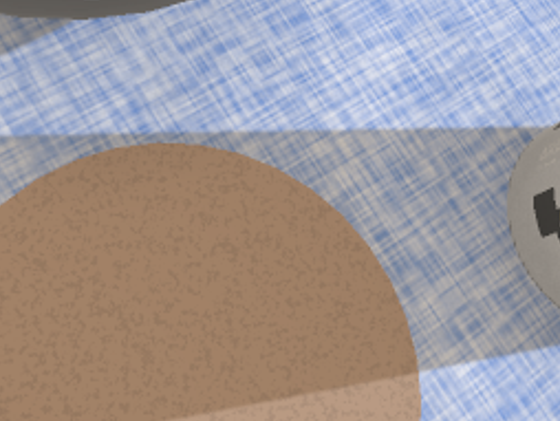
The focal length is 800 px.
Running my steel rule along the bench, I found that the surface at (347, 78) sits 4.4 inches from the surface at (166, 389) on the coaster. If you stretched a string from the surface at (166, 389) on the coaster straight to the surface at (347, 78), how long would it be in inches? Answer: 4.4 inches
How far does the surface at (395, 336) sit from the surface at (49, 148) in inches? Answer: About 4.4 inches
